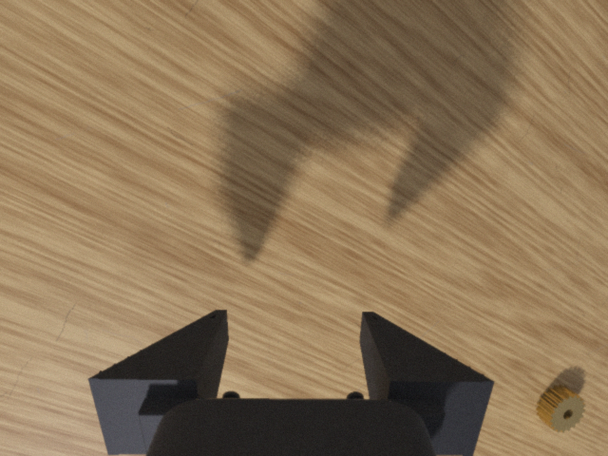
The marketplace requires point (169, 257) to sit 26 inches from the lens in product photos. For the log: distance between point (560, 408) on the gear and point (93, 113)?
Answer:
12 inches.
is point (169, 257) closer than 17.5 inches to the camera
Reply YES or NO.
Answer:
YES.
